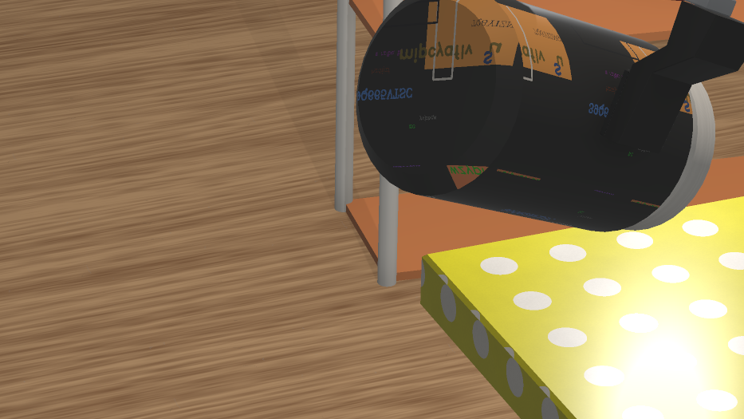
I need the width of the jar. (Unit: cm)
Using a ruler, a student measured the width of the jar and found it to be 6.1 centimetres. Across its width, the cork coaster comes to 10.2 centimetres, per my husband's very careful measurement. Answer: 6.1
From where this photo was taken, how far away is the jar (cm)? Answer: 72.7
